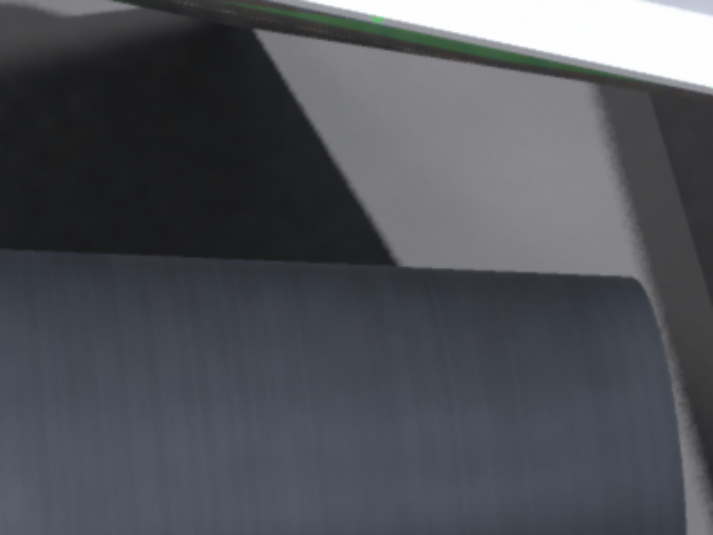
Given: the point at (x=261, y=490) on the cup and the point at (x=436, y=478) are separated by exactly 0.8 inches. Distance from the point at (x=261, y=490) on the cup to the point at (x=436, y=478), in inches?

0.8 inches.

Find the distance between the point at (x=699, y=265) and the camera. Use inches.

20.8 inches.

